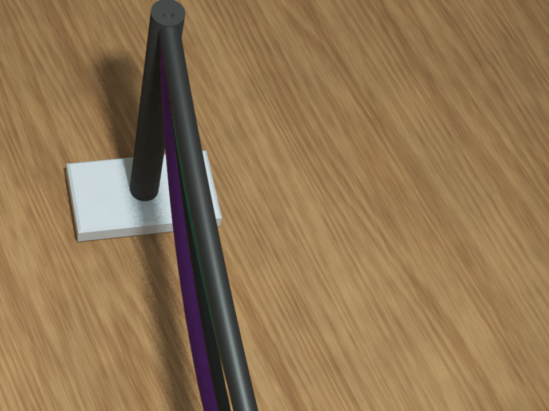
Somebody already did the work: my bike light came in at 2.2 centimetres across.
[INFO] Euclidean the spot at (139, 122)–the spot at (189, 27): 19.5 centimetres
